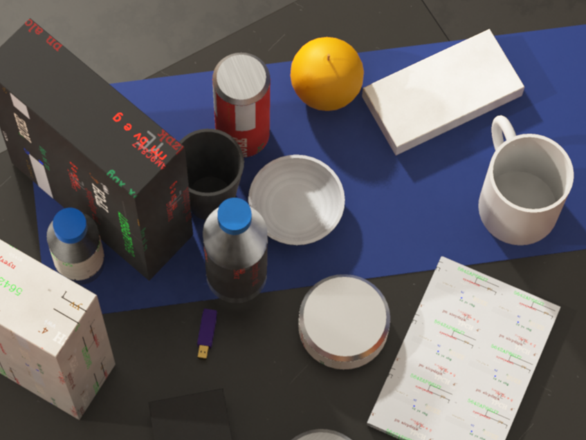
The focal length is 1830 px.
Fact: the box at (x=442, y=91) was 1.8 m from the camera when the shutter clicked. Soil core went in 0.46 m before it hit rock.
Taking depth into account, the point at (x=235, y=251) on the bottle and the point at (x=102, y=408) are 0.21 m apart.
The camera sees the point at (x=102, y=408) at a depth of 1.71 m.
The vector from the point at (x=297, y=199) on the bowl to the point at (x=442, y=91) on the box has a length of 0.18 m.
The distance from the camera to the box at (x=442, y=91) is 1.8 m.
